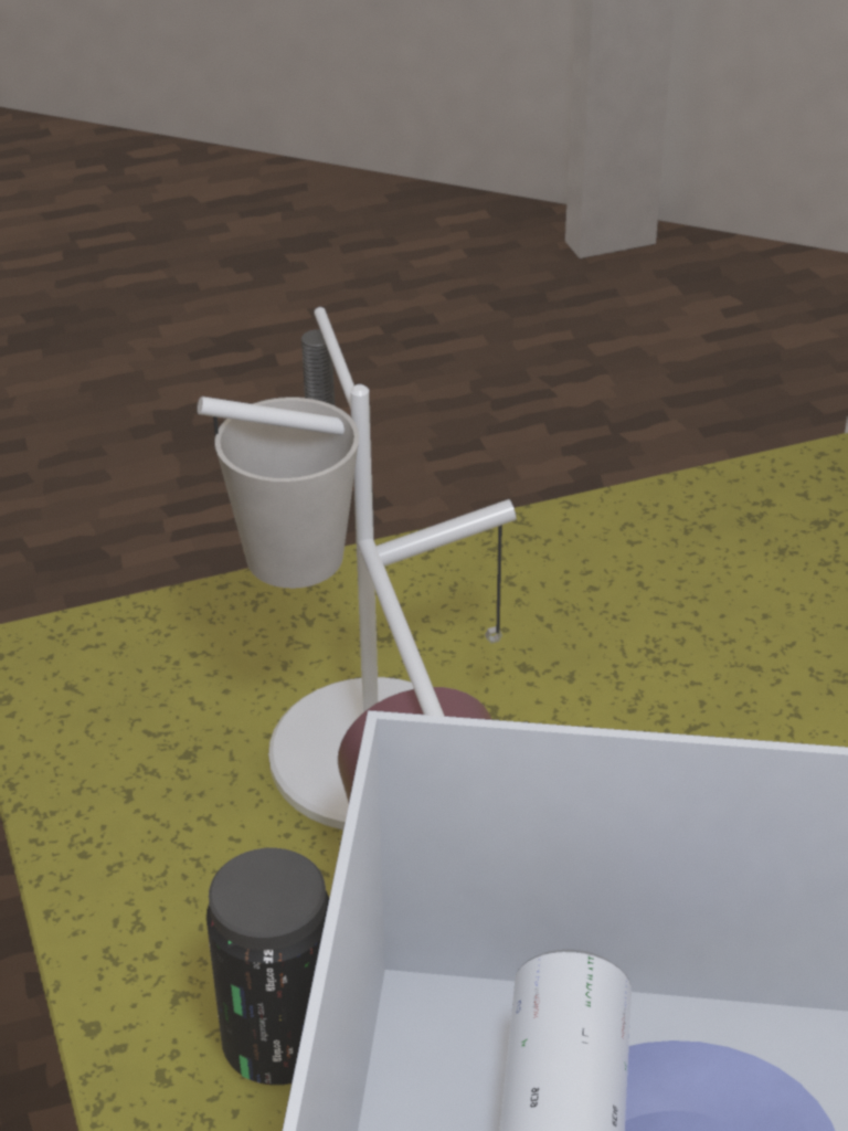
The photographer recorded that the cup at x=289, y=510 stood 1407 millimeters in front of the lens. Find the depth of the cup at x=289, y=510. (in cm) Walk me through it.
Distance ≈ 140.7 cm (from the question)
There's nothing to calculate: the depth is 140.7 cm.
